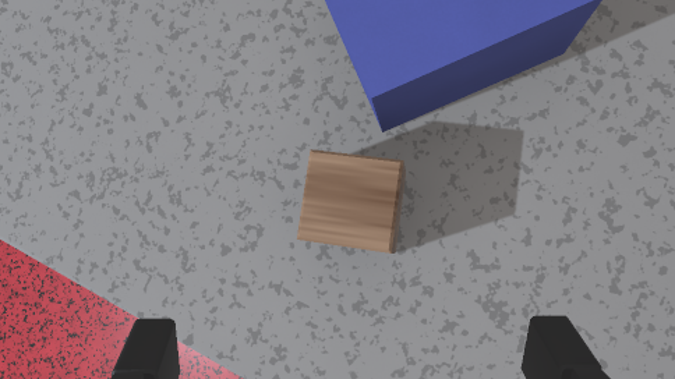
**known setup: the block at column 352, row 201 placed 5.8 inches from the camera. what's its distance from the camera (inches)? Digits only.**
5.8

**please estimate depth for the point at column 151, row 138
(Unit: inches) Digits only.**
7.3

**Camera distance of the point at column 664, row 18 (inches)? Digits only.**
6.5

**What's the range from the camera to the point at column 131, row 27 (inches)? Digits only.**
7.5

